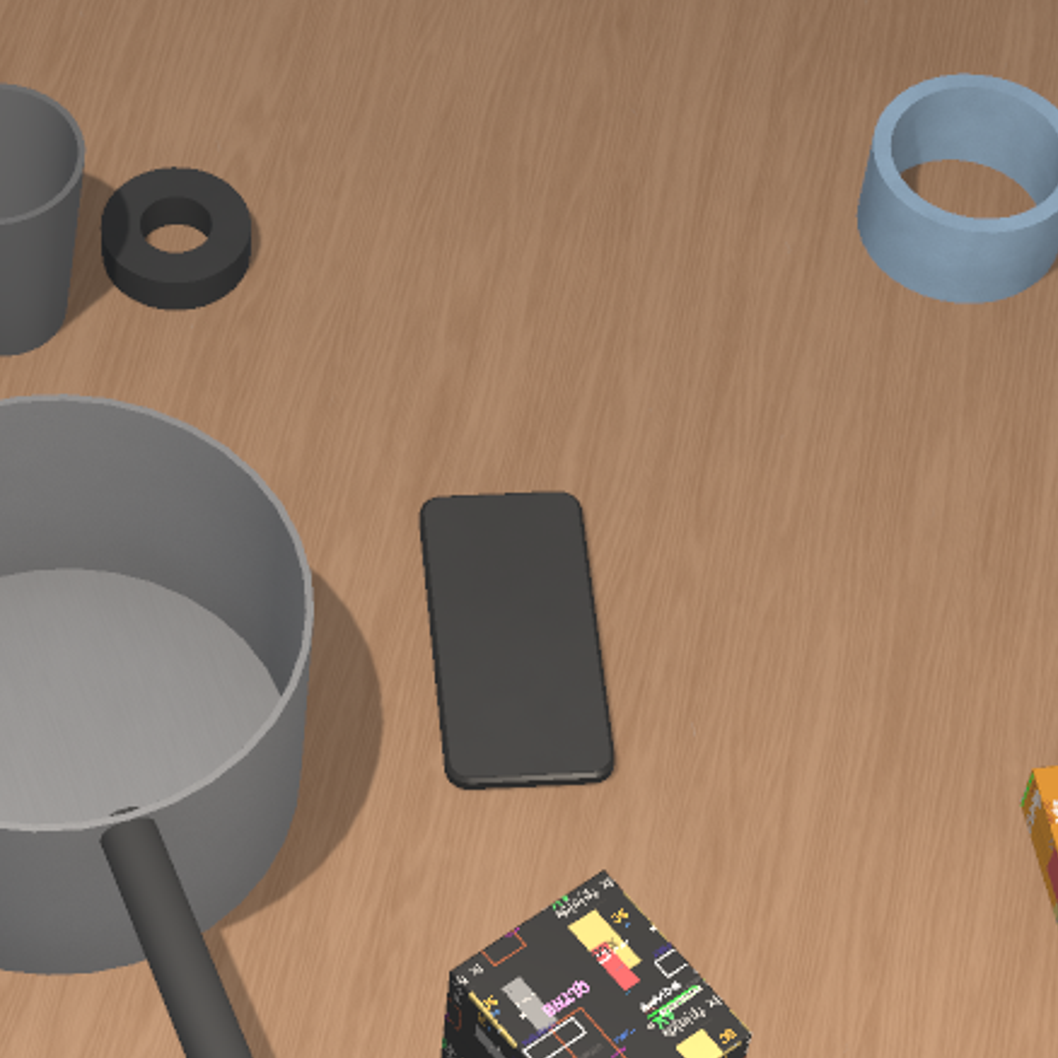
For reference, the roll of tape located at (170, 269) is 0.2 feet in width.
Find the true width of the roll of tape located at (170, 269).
0.2 feet
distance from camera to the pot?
4.5 feet
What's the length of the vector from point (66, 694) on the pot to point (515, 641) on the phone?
0.6 feet
